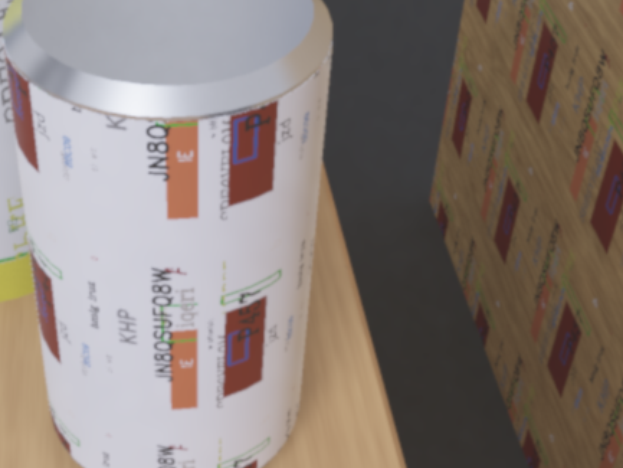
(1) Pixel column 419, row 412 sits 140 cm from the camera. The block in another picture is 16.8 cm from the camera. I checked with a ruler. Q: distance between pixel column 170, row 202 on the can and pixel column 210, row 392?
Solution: 6.5 cm
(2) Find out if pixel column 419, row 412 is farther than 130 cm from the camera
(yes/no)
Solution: yes
